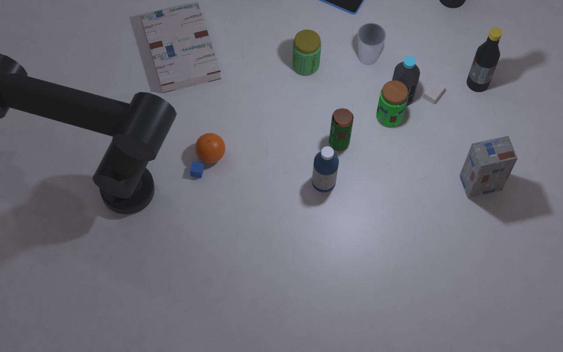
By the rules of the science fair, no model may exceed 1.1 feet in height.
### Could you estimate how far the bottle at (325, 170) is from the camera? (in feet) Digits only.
7.9

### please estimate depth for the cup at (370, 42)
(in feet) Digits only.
8.8

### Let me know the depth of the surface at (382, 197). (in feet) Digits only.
8.3

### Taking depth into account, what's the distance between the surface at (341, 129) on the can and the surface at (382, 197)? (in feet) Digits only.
0.7

